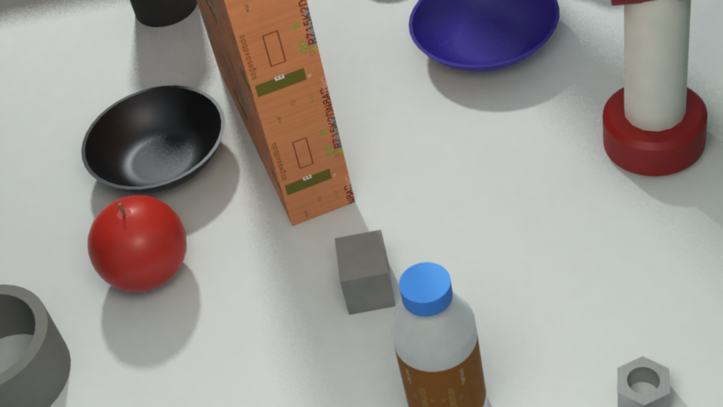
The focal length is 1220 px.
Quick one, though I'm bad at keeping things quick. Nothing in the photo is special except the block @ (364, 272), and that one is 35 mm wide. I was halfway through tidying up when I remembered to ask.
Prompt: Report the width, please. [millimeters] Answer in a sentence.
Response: Measured across, the block @ (364, 272) comes to 35 mm.

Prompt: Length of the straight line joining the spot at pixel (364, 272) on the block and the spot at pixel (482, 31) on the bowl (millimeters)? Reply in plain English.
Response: Straight-line distance, the spot at pixel (364, 272) on the block to the spot at pixel (482, 31) on the bowl: 301 mm.

